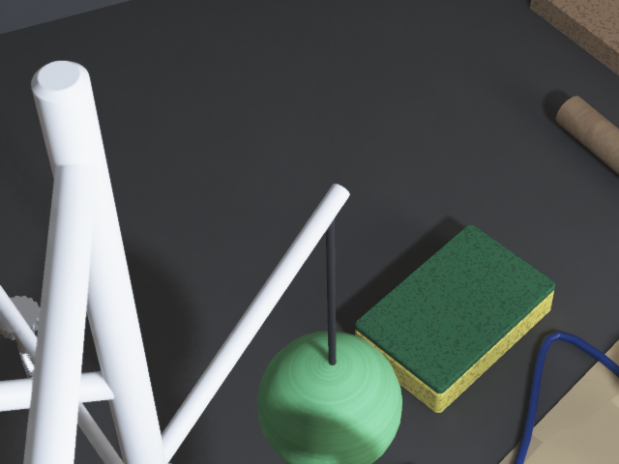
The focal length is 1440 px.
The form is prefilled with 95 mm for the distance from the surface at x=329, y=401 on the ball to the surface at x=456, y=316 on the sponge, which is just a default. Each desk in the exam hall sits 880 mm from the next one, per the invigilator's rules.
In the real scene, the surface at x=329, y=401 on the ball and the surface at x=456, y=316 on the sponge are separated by 291 mm, point to point.
